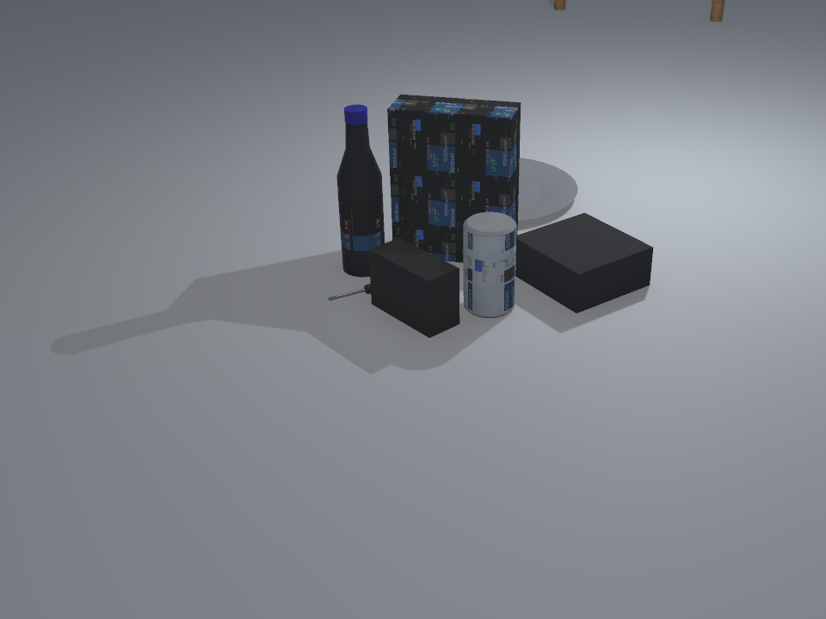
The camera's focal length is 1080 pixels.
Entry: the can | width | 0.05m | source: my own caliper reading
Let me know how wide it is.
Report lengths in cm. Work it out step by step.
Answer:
True size = 5.0 cm (given)
There's nothing to calculate: the width is 5.0 cm.
